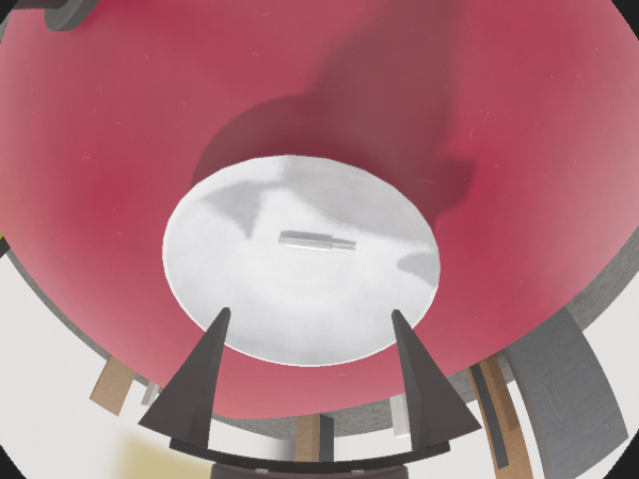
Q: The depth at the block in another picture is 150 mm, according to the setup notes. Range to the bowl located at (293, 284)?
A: 190 mm from the camera.
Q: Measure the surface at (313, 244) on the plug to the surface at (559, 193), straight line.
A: roughly 240 mm
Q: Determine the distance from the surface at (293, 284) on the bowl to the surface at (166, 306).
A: approx 165 mm
